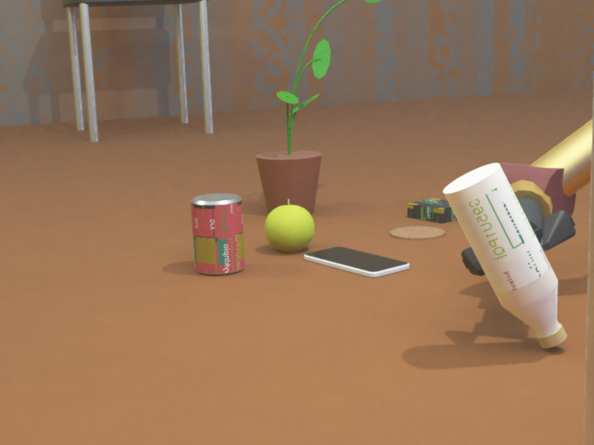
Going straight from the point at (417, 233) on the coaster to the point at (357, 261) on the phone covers 224 mm.
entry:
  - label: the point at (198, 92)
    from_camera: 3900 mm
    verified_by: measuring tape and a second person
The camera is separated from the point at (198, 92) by 3900 mm.
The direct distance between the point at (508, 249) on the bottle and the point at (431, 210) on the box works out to 720 mm.
